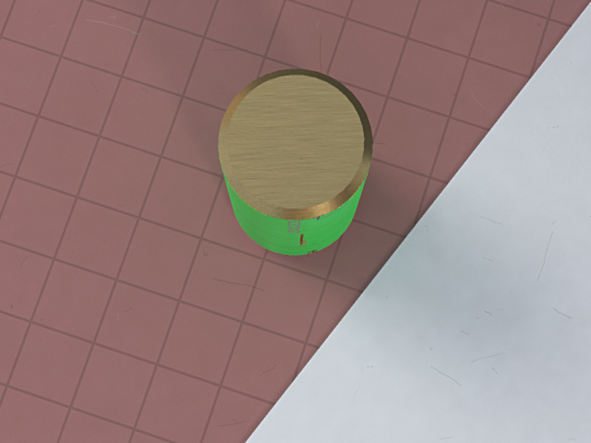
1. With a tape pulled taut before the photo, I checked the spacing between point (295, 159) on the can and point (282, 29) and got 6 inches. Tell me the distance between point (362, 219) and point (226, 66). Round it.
Around 4 inches.
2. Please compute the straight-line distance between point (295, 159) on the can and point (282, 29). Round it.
6 inches.
